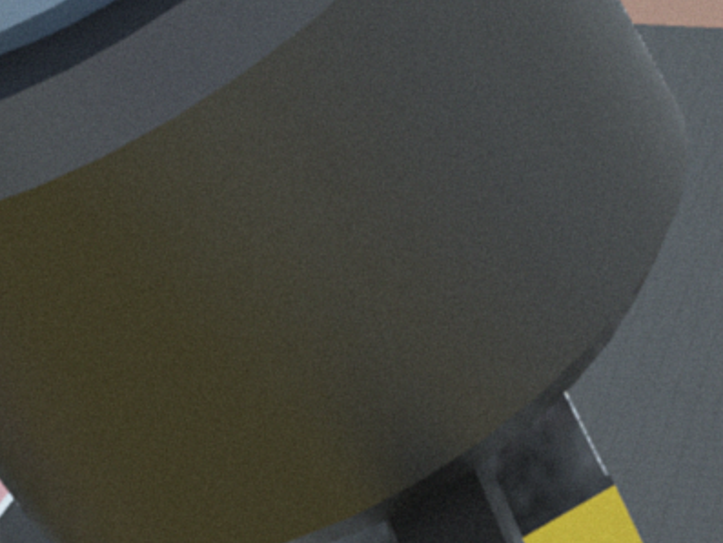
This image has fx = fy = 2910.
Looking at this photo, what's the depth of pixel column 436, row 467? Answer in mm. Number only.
215
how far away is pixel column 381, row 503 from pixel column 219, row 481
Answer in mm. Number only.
12
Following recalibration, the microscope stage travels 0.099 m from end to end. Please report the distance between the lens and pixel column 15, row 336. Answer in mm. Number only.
211
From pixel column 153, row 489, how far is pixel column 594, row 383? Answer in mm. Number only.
3103
